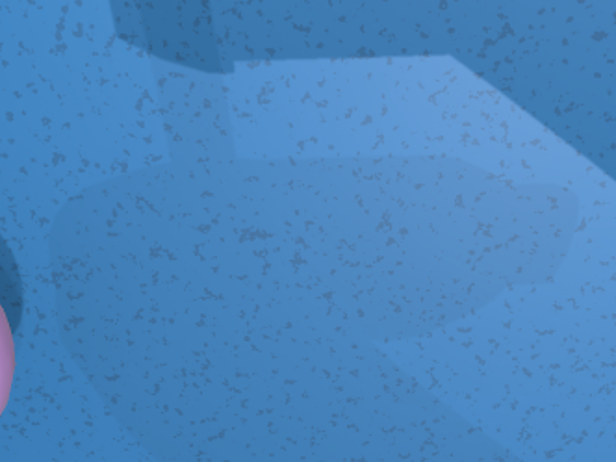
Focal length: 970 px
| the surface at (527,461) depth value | 30 cm |
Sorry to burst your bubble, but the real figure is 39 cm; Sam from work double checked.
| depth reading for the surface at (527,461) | 39 cm |
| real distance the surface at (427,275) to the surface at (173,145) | 10 cm |
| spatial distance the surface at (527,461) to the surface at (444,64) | 17 cm |
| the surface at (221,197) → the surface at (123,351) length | 8 cm |
